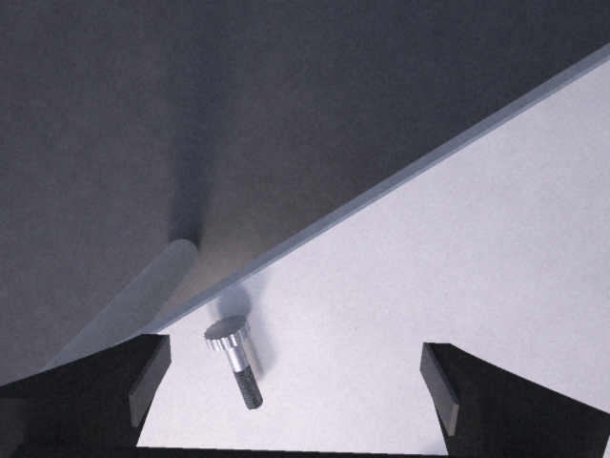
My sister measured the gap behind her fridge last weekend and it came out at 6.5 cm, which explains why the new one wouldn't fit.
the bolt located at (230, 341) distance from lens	24.3 cm
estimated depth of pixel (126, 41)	100.3 cm
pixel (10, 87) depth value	102.9 cm
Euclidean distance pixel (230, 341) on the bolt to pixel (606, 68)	27.2 cm
